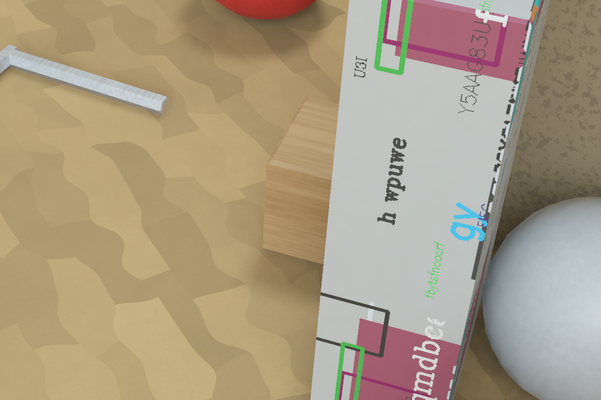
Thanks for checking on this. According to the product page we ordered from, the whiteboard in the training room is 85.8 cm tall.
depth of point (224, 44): 50.9 cm
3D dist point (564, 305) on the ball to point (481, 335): 6.6 cm
